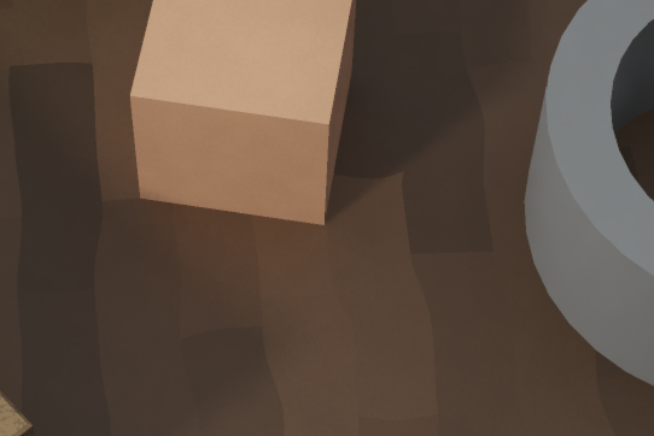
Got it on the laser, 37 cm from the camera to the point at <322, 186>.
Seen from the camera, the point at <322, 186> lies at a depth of 37 cm.
